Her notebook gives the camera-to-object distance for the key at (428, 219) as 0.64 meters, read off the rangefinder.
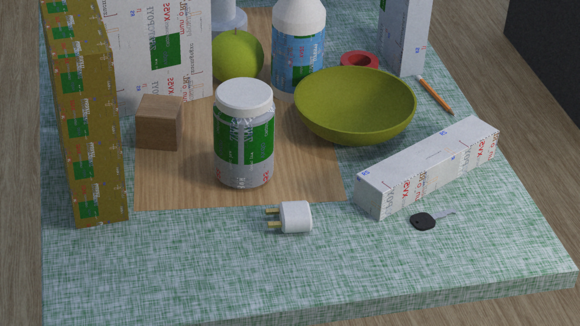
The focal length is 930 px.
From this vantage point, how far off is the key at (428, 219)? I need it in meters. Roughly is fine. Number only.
0.64

